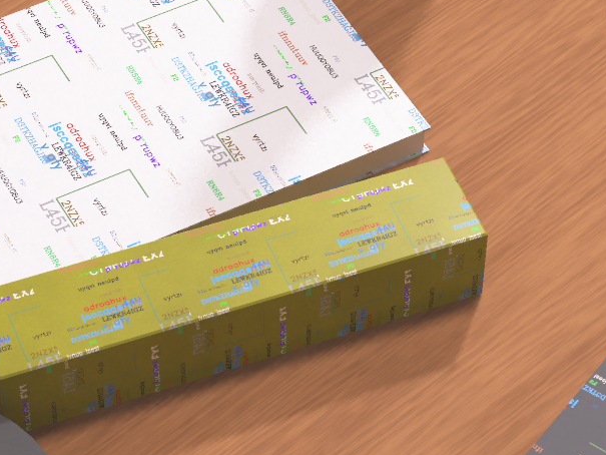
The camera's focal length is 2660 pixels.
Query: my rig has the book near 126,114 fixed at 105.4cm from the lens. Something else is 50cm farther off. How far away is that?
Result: 155.4cm
